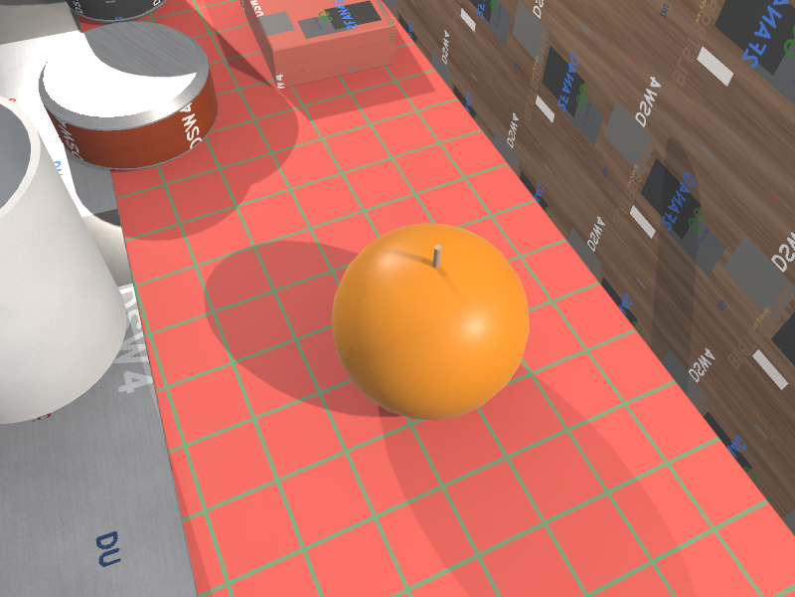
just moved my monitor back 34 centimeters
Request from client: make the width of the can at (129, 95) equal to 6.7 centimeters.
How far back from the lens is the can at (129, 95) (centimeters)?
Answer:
34.7 centimeters
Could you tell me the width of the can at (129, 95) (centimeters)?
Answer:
8 centimeters
